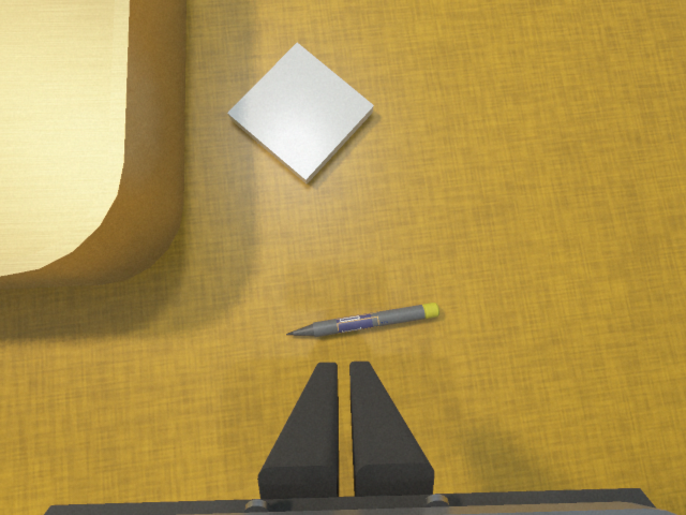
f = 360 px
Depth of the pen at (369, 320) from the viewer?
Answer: about 226 mm
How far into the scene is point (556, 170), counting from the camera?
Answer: about 253 mm
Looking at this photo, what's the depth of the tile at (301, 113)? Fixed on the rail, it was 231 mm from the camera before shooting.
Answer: 231 mm
